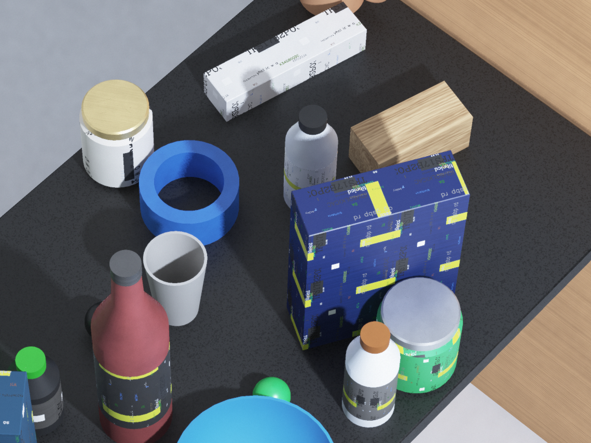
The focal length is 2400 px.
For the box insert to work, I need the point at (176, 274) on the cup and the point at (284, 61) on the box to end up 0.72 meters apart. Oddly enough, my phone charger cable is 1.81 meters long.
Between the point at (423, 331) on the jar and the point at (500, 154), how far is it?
Approx. 0.32 meters.
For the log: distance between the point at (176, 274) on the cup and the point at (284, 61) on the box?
Approx. 0.3 meters.
